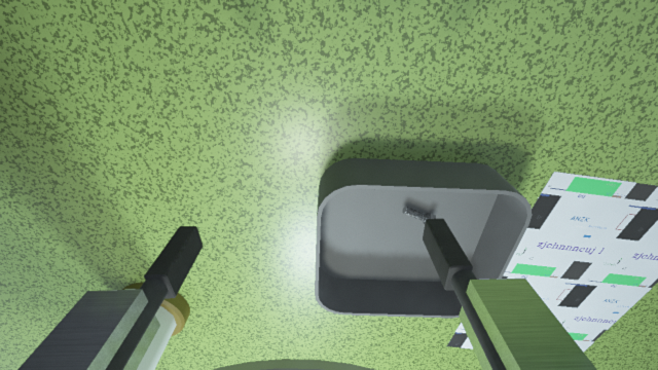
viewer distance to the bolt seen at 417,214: 11.2 in
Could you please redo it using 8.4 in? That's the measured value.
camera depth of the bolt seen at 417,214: 8.4 in
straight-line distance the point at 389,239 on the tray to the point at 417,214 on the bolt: 1.4 in
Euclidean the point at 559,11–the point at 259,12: 6.4 in
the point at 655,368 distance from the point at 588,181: 12.8 in
